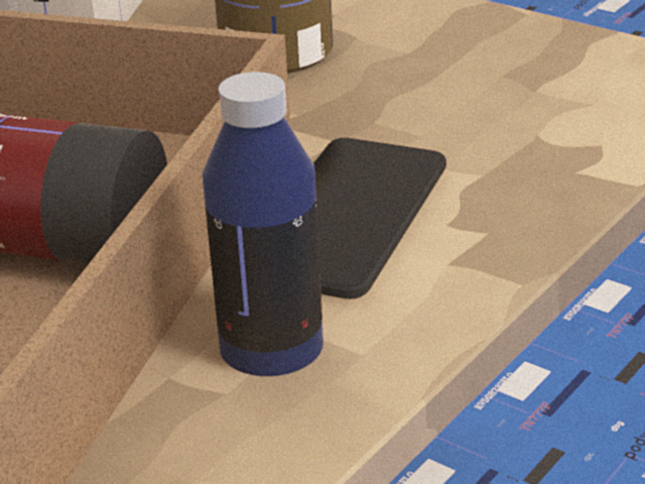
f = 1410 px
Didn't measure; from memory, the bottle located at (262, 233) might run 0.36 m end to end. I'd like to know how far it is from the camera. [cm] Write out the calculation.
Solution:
True span ≈ 15.1 cm
Edges: (252, 72), (270, 376)
Span in pixels = √((270 − 252)² + (376 − 72)²) = 305 px
Depth = focal length × true span / span in pixels = 1410 × 15.1 / 305 = 69.8 cm
